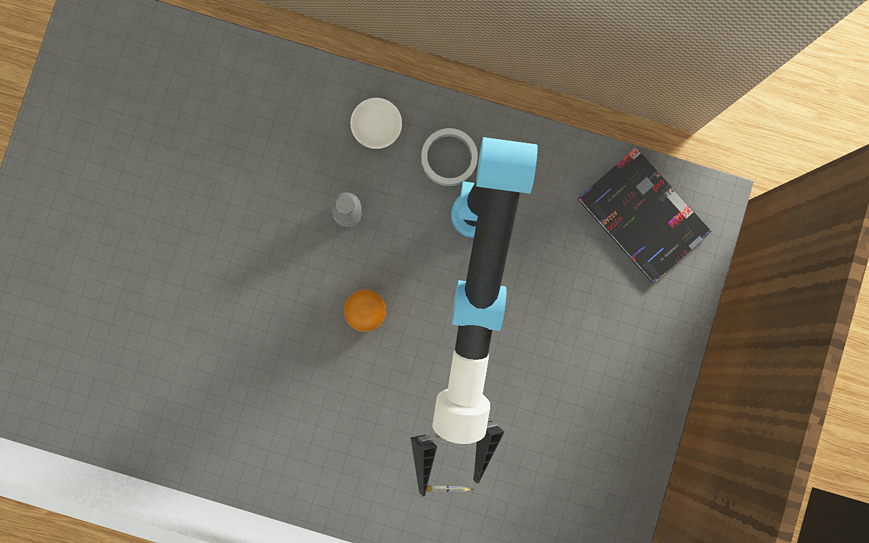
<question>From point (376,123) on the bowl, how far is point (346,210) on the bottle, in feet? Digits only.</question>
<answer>0.7</answer>
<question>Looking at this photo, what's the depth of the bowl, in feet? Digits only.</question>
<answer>7.2</answer>
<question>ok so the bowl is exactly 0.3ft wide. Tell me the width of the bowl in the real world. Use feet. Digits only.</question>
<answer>0.3</answer>
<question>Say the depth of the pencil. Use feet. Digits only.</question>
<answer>6.2</answer>
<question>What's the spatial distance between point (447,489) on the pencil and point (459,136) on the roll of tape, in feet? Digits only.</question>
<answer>2.2</answer>
